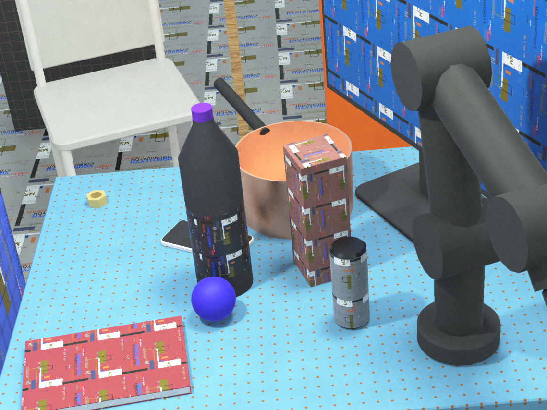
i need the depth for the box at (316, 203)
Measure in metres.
I'd estimate 1.57 metres.
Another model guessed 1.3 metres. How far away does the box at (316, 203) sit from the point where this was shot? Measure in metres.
Roughly 1.57 metres from the viewpoint.
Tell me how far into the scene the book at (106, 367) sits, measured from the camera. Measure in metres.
Looks like 1.51 metres.
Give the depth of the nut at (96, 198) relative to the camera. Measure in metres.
1.88 metres.
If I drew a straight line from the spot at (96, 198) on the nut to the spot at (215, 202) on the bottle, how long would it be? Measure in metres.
Estimated: 0.41 metres.
